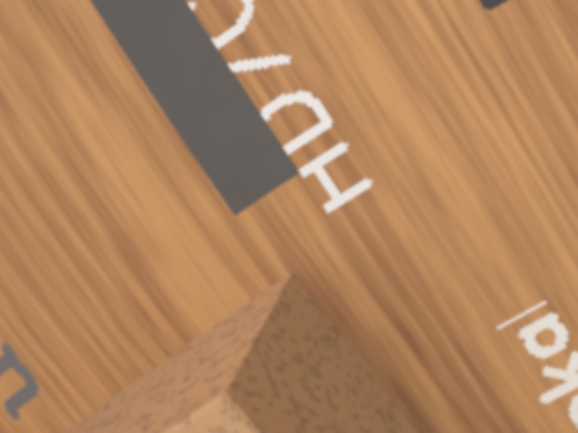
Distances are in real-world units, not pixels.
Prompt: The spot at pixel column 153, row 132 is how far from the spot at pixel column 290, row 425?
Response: 79 millimeters

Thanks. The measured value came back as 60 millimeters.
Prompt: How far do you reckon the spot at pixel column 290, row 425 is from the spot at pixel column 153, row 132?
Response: 60 millimeters

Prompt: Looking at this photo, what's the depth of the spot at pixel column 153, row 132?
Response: 140 millimeters

